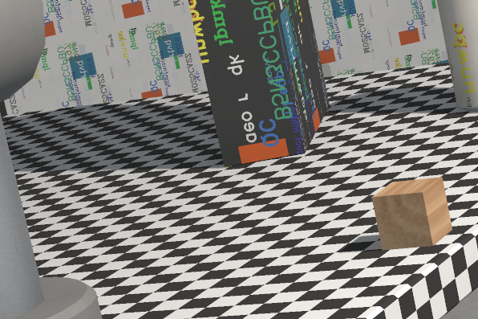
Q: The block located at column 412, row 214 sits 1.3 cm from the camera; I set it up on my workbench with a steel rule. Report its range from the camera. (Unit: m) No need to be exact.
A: I think there's been a mix-up: it looks like 1.3m, not 1.3 cm.
